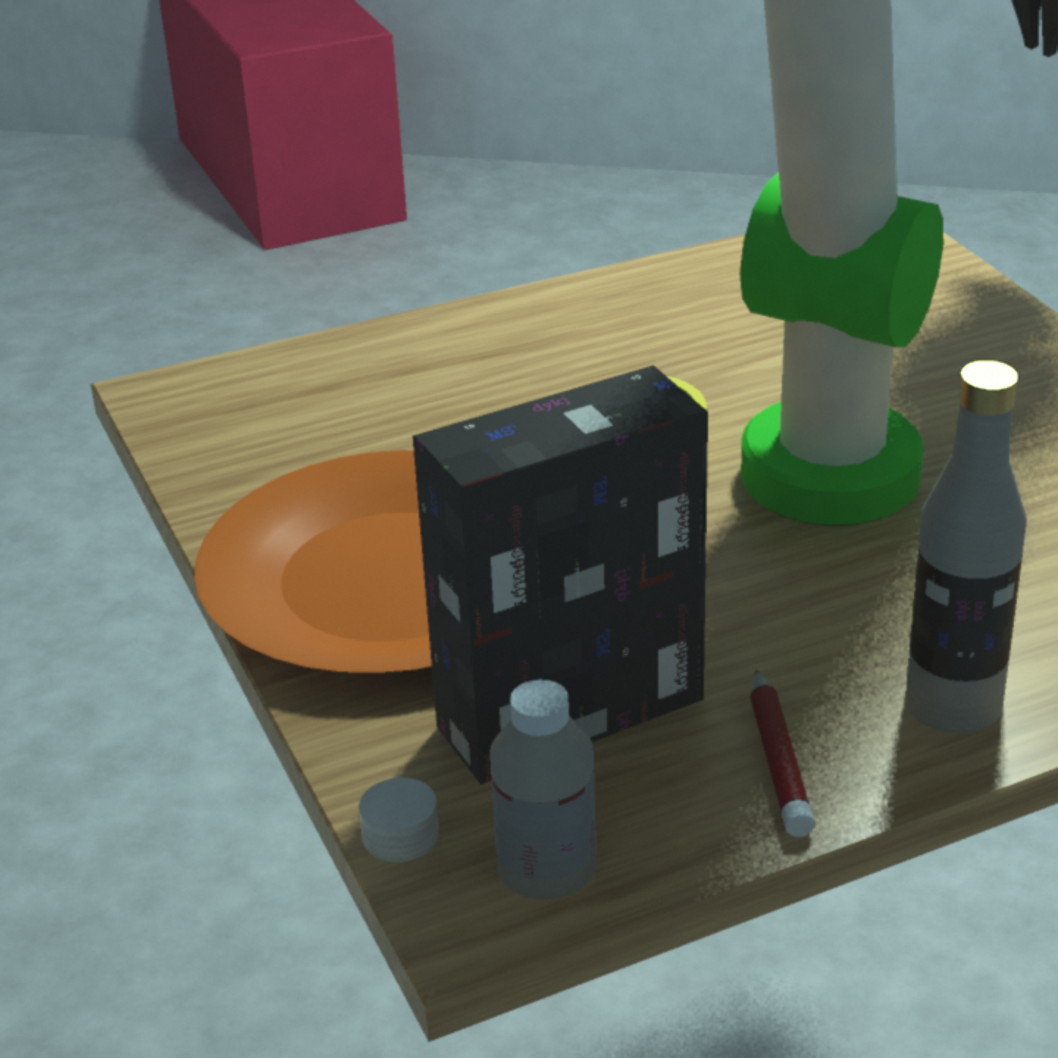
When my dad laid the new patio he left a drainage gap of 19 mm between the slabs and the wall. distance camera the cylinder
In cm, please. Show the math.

Actual span ≈ 4.2 cm
Edge pixels: (360, 823), (436, 816)
Span in the image = sqrt((436 - 360)^2 + (823 - 816)^2) = 76 px
Focal length ≈ 1980 px
Distance from the camera = focal length * actual span / span in the image = 1980 * 4.2 / 76 = 109.4 cm
